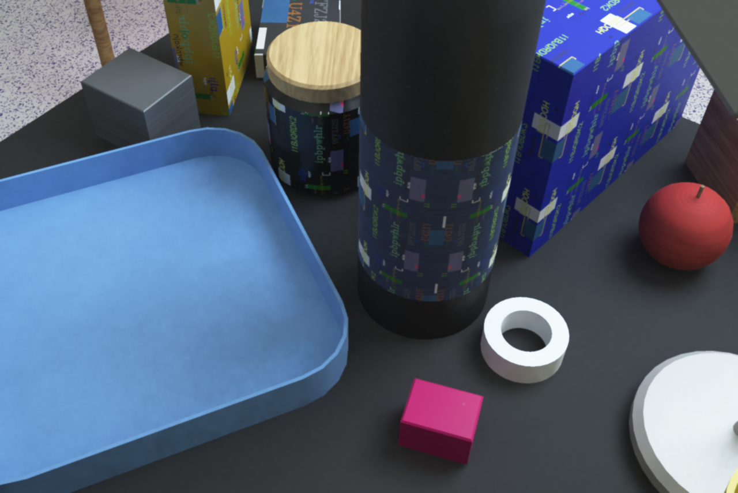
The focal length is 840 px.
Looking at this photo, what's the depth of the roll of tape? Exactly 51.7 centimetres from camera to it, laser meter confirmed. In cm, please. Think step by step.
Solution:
Depth ≈ 51.7 cm, as given
So the depth is 51.7 cm.
